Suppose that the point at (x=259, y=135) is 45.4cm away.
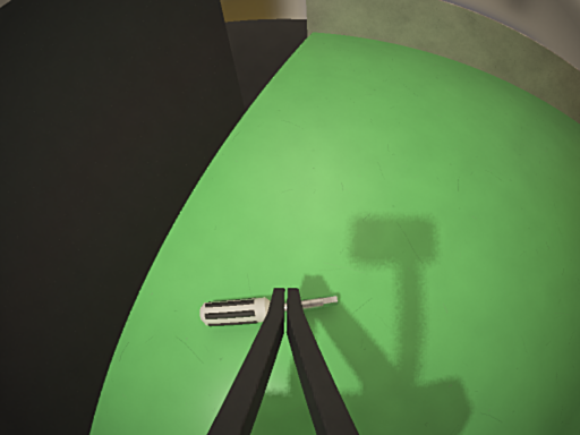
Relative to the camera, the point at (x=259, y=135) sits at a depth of 45.4cm.
